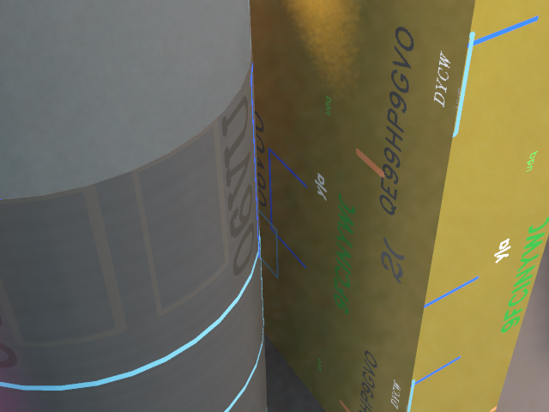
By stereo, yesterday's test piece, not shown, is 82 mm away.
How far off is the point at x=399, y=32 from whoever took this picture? Approx. 151 mm
